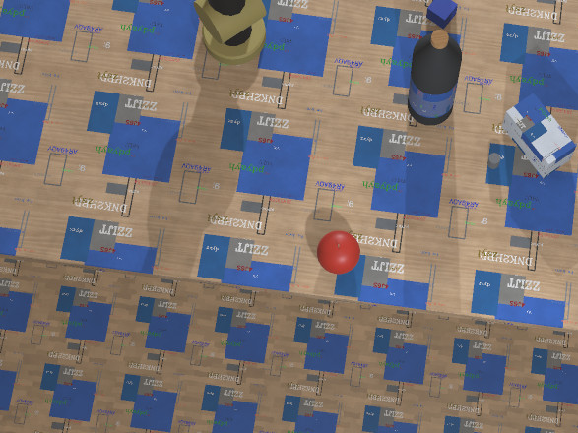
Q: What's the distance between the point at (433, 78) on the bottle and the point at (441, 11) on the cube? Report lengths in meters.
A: about 0.29 m
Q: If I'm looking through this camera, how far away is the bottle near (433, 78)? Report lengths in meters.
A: about 2.67 m
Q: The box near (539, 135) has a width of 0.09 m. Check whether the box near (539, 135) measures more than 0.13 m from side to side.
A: no
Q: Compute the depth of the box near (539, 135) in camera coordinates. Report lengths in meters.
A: about 2.96 m
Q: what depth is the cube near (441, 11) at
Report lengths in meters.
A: about 3.08 m
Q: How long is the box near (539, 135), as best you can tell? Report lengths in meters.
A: about 0.15 m
